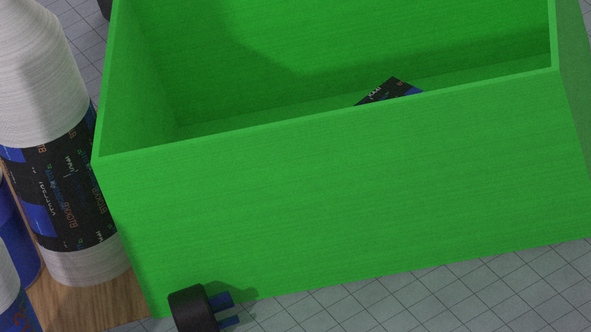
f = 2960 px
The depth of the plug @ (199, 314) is 2.4 metres.
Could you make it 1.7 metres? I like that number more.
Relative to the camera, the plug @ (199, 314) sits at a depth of 2.4 metres.
